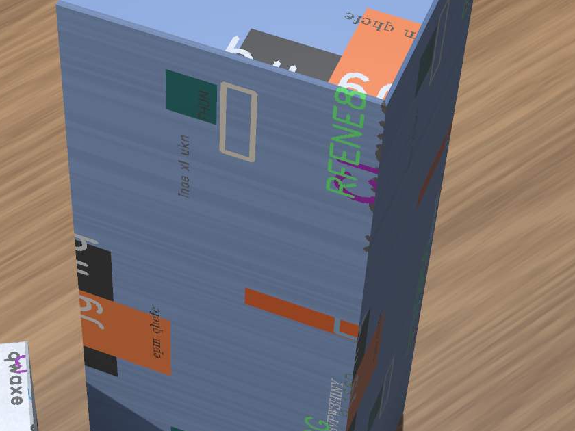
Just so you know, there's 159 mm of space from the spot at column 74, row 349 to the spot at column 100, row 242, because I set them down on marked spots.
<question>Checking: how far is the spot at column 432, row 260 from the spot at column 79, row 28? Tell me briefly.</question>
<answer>Straight line: 266 mm.</answer>
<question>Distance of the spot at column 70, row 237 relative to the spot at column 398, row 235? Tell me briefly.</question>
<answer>It comes to 211 mm.</answer>
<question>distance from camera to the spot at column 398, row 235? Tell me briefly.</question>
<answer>It's 448 mm away.</answer>
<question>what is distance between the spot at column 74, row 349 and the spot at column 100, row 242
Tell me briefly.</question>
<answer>I get 159 mm.</answer>
